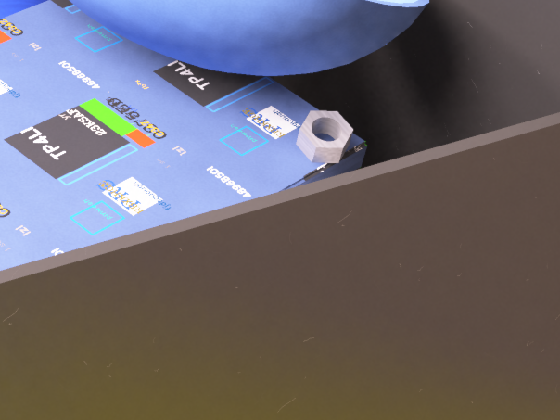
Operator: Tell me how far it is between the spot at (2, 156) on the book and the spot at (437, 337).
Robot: Around 5.9 inches, point to point.
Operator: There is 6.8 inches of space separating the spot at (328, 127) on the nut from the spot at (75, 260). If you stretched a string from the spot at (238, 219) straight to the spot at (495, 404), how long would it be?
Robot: I get 5.3 inches.
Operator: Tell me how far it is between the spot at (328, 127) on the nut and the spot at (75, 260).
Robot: Using the given value, 6.8 inches.
